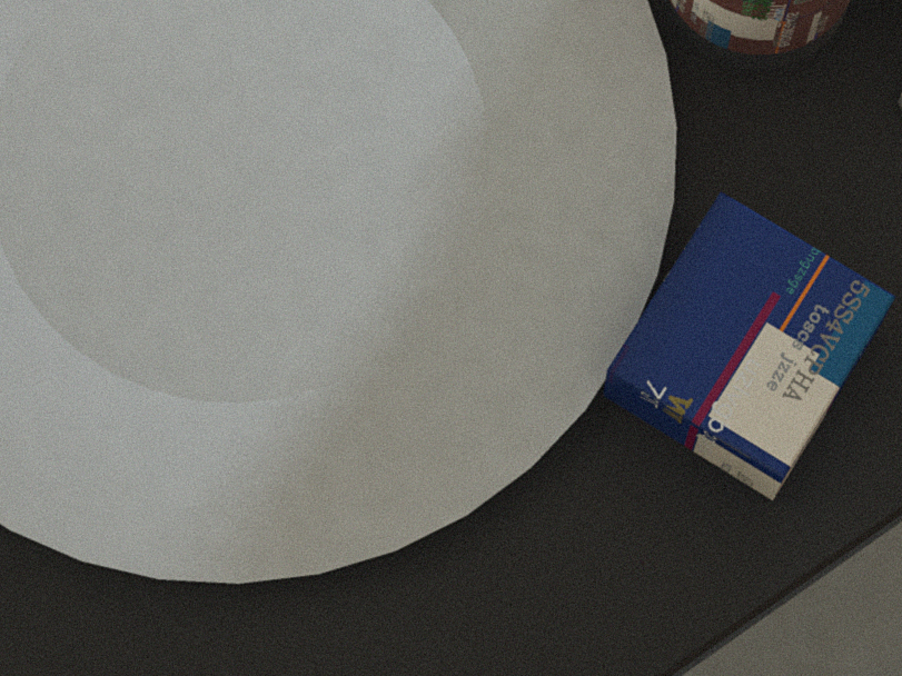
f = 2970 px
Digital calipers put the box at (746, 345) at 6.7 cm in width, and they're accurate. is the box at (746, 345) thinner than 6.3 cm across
No
